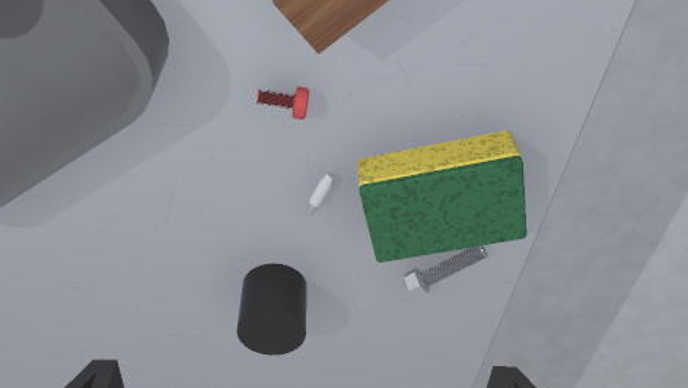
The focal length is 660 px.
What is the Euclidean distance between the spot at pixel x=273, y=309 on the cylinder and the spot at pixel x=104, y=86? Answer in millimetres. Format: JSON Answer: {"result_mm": 184}
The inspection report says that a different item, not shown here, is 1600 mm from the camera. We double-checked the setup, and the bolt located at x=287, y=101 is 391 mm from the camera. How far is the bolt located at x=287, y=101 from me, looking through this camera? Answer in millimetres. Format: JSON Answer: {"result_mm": 391}
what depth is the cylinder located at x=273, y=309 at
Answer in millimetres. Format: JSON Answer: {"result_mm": 451}
